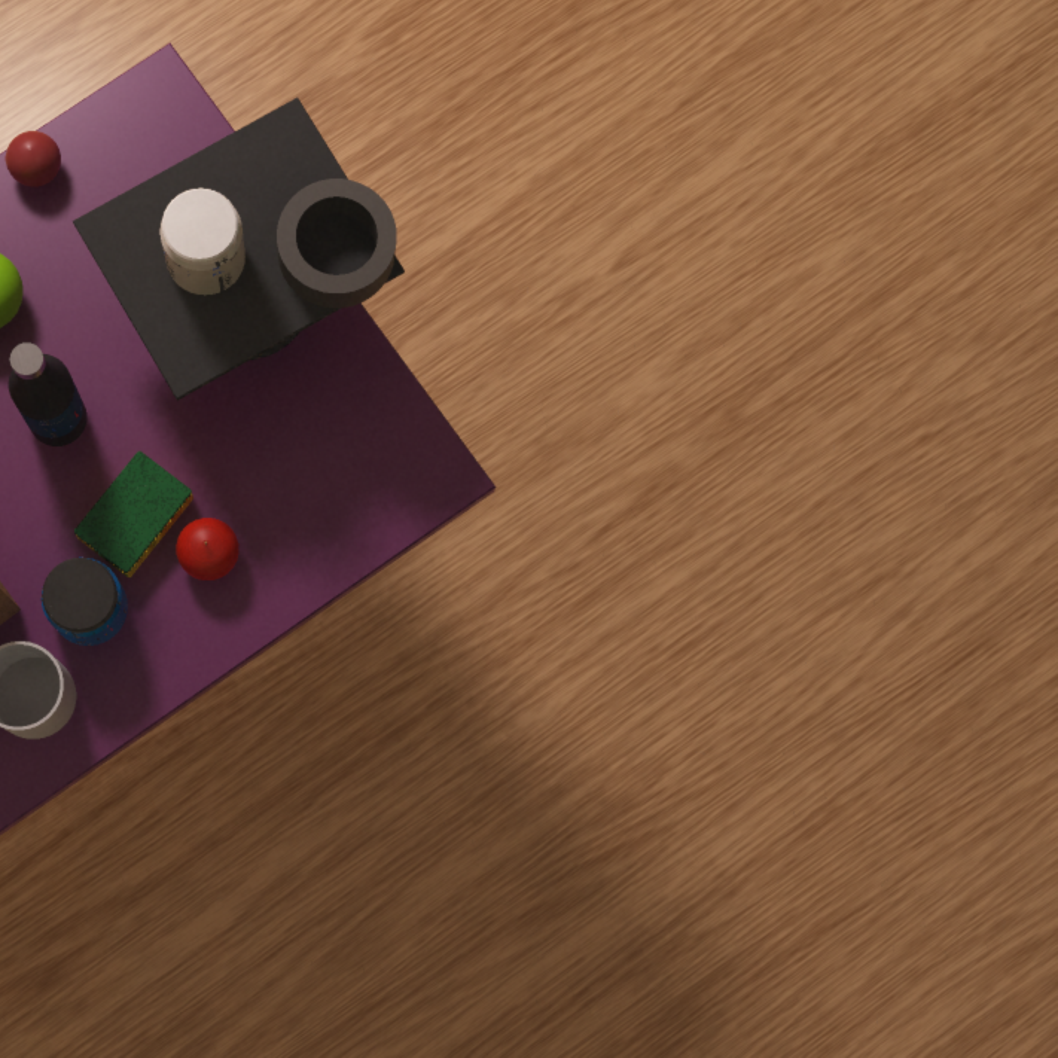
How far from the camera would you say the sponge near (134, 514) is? ~2.04 m
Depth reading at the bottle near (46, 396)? ~1.93 m
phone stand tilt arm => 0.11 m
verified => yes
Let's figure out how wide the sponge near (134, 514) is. ~0.07 m
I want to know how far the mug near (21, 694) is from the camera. ~2.03 m
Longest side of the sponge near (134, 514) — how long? ~0.11 m
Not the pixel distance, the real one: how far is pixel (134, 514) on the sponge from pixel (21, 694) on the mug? ~0.21 m
